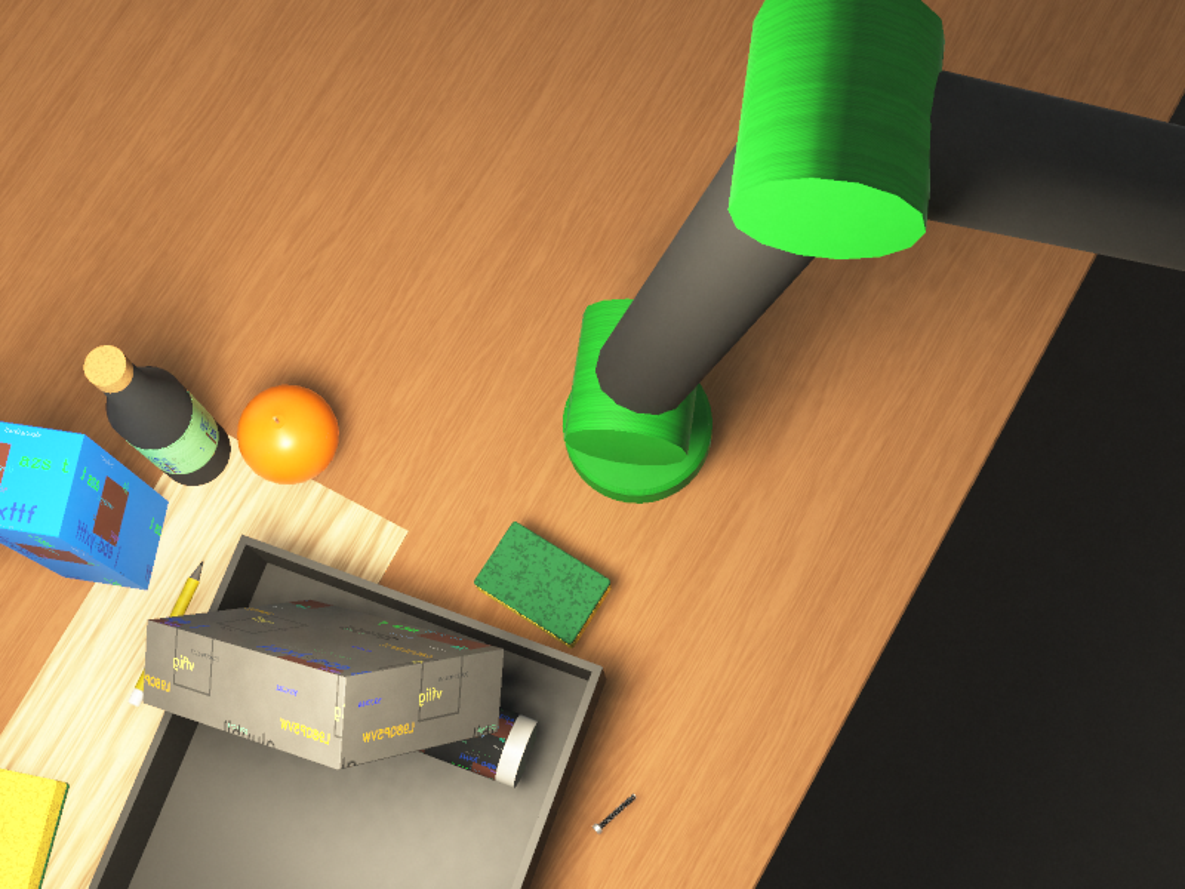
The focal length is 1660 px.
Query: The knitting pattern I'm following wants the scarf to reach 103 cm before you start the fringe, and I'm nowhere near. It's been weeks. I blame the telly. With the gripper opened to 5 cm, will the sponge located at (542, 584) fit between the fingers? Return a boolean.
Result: false
